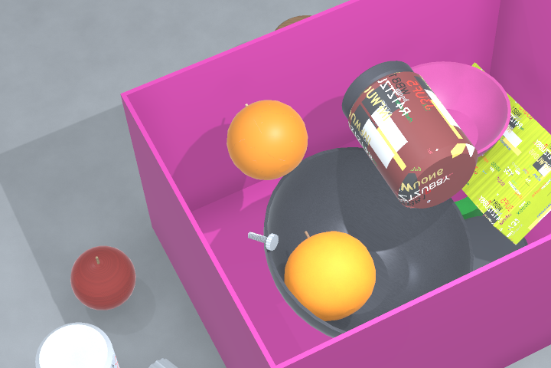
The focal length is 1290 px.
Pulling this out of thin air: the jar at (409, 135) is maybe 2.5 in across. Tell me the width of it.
About 3.1 in.
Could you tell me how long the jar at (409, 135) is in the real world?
About 5.2 in.
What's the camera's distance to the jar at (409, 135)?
About 42.9 in.
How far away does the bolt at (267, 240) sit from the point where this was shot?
About 43.4 in.
